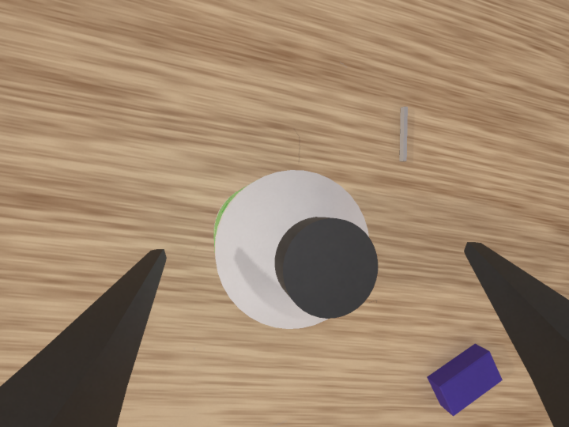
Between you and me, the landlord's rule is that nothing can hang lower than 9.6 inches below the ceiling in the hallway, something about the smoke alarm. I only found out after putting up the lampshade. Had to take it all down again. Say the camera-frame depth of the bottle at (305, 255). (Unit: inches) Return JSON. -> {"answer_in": 3.8}
